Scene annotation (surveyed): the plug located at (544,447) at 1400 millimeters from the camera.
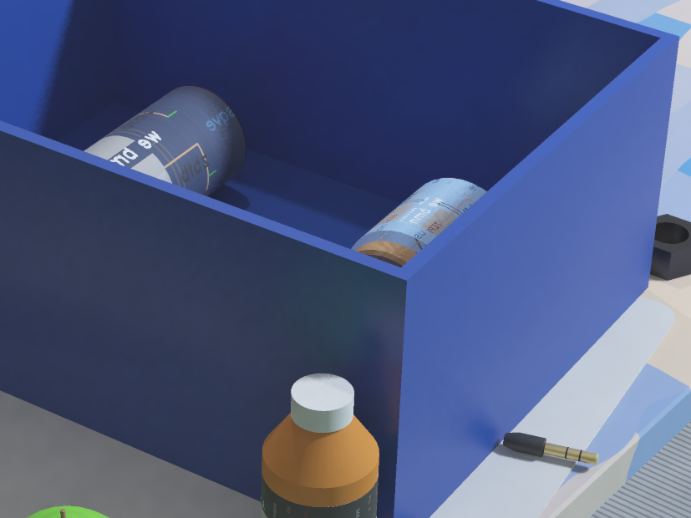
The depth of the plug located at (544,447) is 1400 millimeters.
